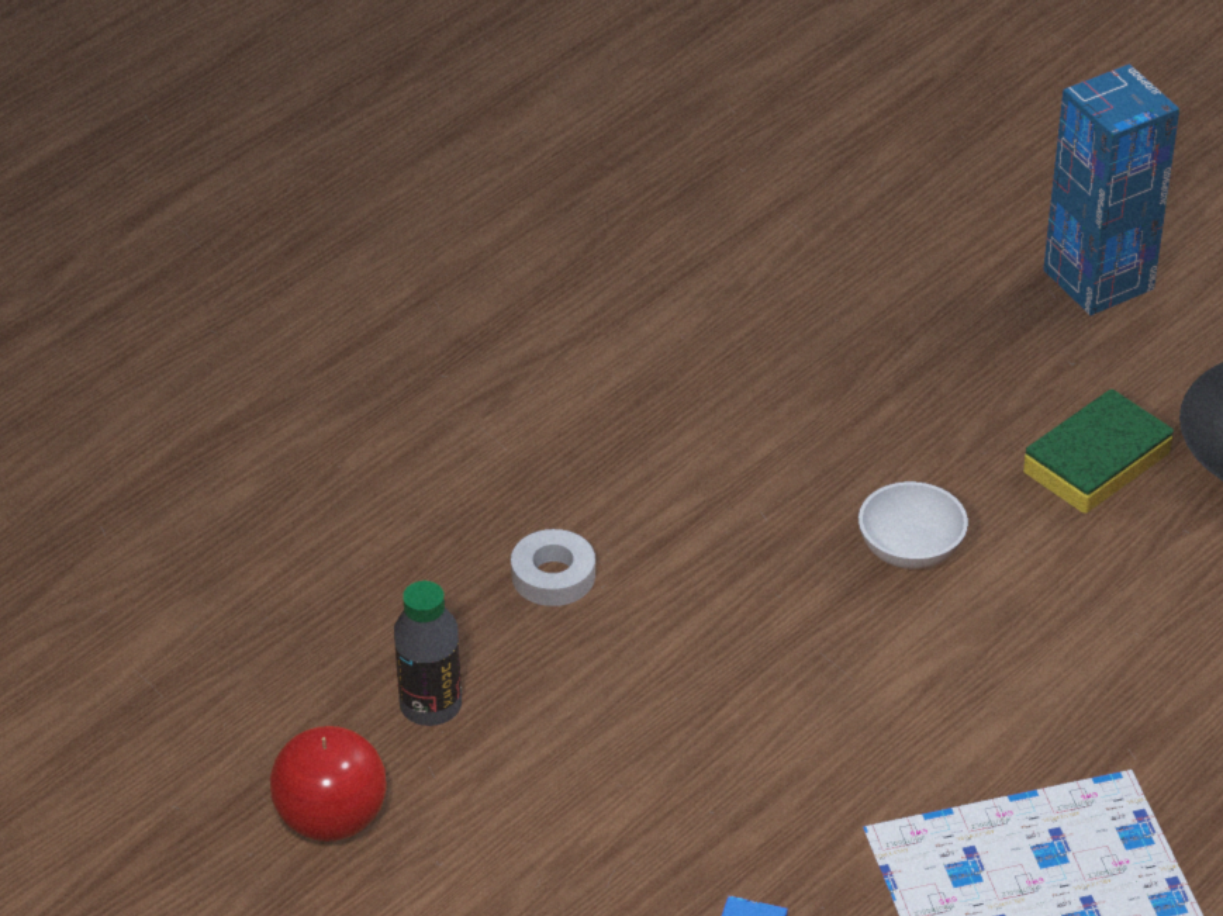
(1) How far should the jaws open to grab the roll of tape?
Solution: 0.06 meters.
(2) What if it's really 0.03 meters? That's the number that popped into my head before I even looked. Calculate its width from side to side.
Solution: 0.06 meters.
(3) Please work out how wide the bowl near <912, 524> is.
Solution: 0.08 meters.
